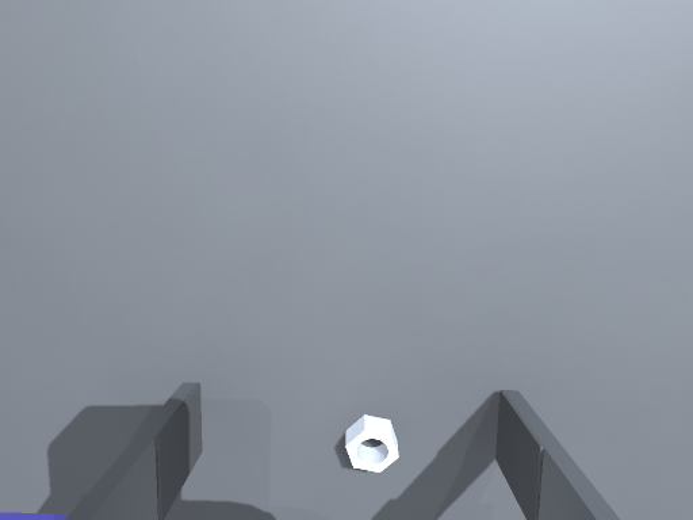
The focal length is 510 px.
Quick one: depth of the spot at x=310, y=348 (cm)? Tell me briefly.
Looks like 13.5 centimetres.
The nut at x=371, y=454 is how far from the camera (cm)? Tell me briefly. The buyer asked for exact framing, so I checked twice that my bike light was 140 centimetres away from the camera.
That's 14.3 centimetres.
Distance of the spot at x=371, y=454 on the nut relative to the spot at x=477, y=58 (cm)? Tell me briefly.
roughly 10.5 centimetres
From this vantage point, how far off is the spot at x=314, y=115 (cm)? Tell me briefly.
Somewhere near 11.4 centimetres.
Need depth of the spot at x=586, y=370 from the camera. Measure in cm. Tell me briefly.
The camera is 13.5 centimetres from the spot at x=586, y=370.
